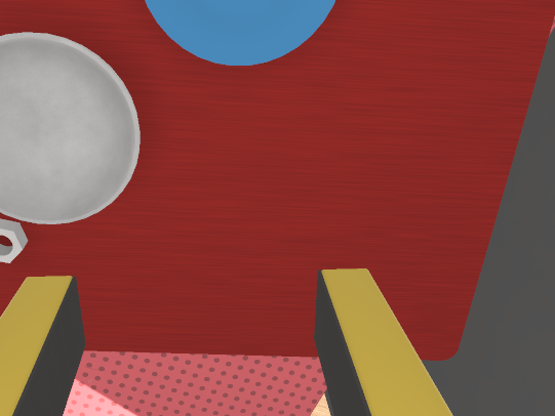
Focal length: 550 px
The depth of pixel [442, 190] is 502 millimeters.
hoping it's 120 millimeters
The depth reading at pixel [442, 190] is 502 millimeters.
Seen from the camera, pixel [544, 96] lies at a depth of 712 millimeters.
